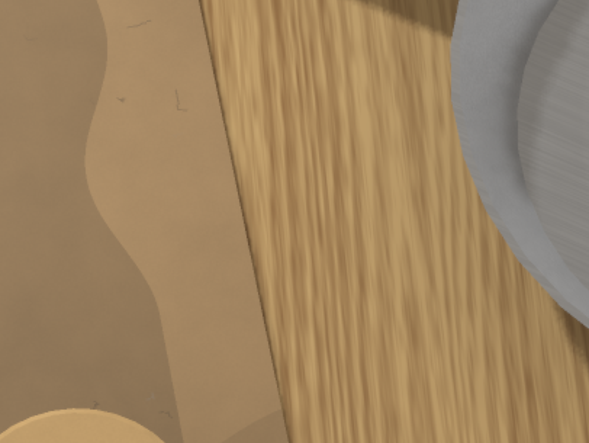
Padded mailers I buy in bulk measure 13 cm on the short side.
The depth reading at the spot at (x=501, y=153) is 89.6 cm.
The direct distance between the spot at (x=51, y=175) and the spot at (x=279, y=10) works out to 10.5 cm.
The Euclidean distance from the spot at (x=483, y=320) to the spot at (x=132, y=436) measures 21.4 cm.
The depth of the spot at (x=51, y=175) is 90.6 cm.
